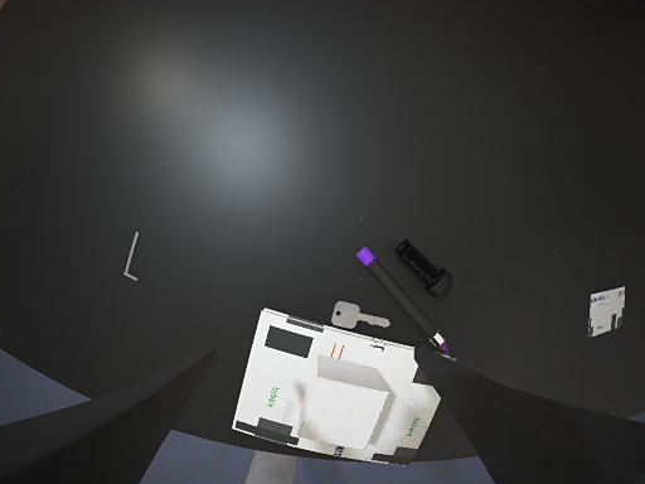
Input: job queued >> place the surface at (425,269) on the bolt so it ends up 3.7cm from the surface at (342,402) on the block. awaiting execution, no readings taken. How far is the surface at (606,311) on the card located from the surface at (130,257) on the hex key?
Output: 55.5cm
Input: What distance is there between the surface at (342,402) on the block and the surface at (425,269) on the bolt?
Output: 12.6cm
